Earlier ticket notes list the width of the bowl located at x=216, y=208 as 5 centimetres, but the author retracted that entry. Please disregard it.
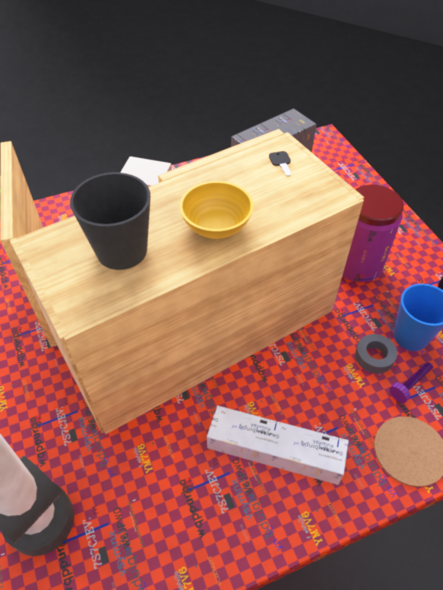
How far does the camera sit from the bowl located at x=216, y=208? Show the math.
Physical span ≈ 8.3 cm
Endpoints: (180, 209), (252, 209)
Span in the image = 252 - 180 = 72 px
Focal length ≈ 520 px
Depth = focal length × physical span / span in the image = 520 × 8.3 / 72 = 59.9 cm
